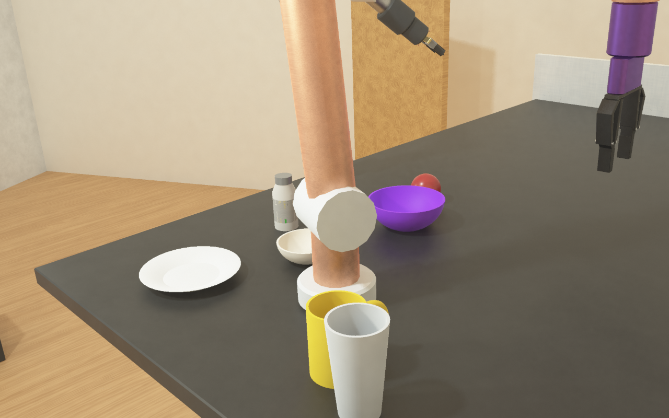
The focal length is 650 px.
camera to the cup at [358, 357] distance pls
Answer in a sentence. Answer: The camera is 63.2 cm from the cup at [358, 357].
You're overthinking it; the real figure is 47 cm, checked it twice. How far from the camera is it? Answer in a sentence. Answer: That's 47 cm.
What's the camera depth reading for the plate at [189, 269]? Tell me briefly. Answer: Depth: 75.1 cm.
